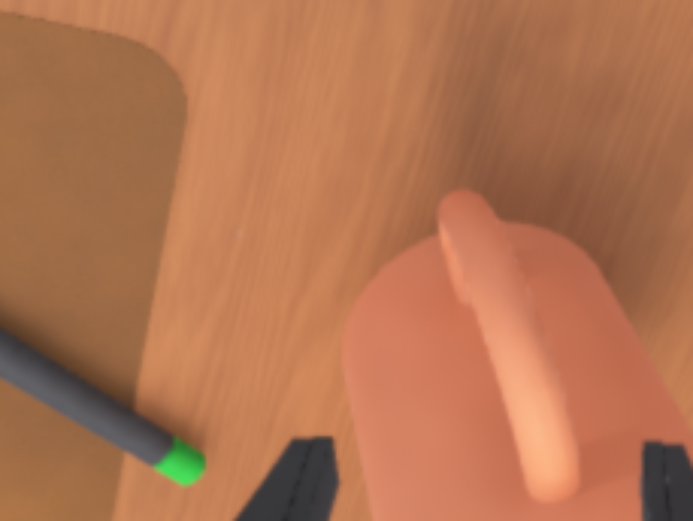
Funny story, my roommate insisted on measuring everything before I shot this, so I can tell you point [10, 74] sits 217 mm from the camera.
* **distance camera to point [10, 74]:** 217 mm
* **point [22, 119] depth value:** 222 mm
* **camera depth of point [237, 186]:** 236 mm
